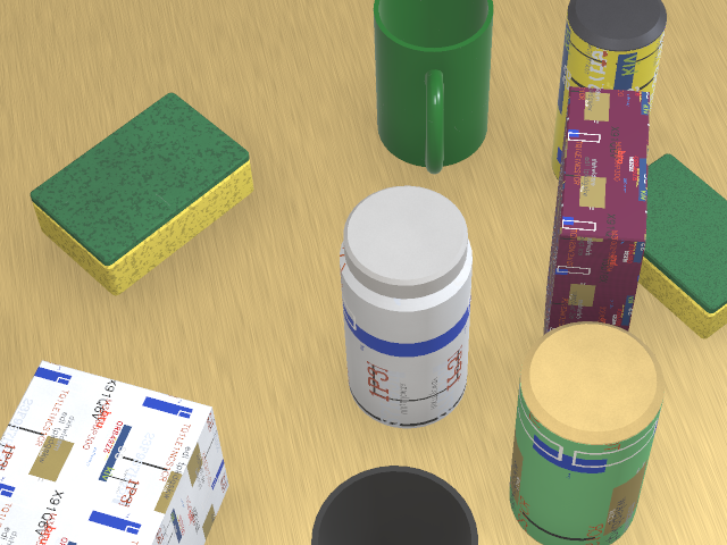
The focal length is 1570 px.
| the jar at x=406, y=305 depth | 74.7 centimetres. |
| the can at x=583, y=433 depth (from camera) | 70.3 centimetres. |
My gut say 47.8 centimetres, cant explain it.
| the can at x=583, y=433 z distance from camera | 70.3 centimetres. |
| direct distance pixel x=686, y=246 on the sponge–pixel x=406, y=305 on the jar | 20.3 centimetres. |
